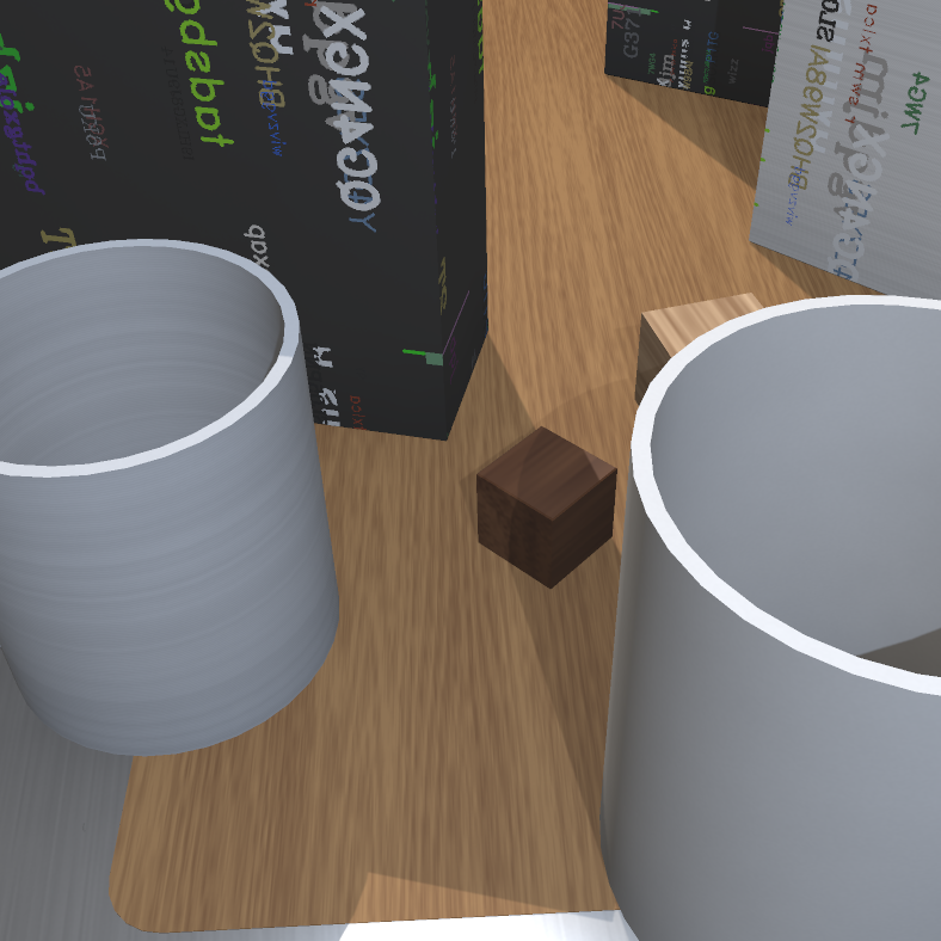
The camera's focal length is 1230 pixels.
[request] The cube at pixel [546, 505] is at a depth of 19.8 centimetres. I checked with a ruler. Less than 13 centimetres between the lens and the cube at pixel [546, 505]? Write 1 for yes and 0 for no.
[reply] 0
